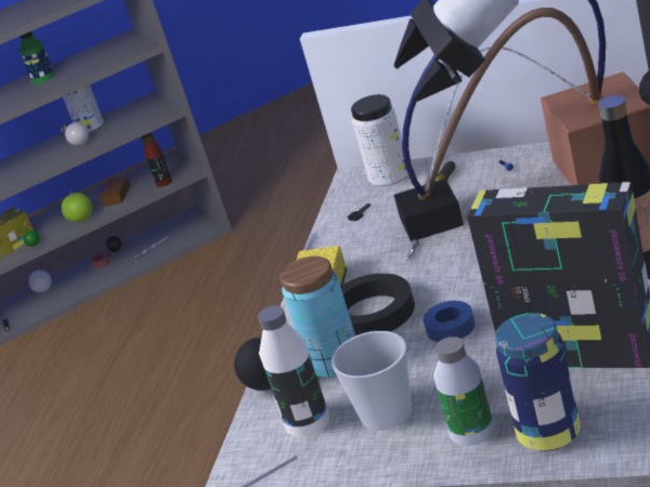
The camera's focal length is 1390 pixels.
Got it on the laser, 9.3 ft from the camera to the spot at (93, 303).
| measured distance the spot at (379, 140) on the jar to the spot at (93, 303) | 4.3 ft. |
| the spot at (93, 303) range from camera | 9.3 ft. |
